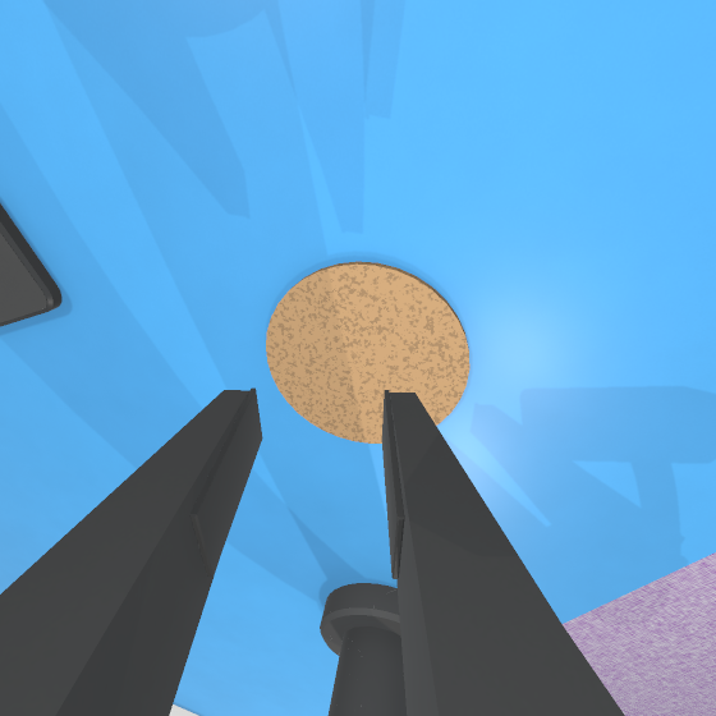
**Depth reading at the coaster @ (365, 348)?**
roughly 17 cm

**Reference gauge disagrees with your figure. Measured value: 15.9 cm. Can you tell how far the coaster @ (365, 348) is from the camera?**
15.9 cm

